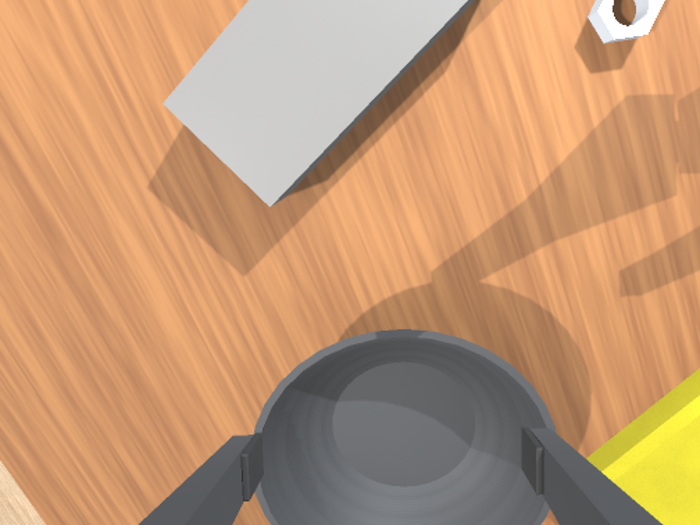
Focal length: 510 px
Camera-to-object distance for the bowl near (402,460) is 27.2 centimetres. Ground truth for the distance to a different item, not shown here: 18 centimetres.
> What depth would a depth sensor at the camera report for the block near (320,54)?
~19.7 centimetres
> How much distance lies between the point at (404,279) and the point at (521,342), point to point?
~6.8 centimetres
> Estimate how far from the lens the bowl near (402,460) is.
27.2 centimetres
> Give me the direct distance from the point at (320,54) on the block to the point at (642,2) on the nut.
~13.3 centimetres
